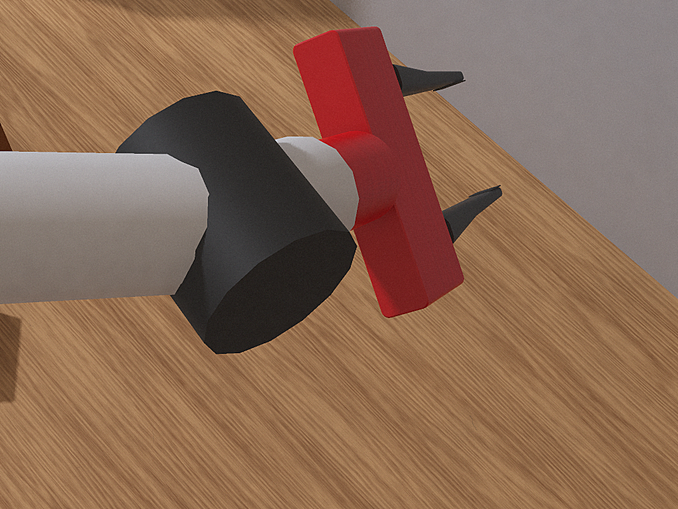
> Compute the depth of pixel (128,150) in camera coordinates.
19.8 in
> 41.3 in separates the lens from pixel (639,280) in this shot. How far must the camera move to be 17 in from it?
24.3 in
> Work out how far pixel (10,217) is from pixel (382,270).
9.8 in
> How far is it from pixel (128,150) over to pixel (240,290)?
2.9 in
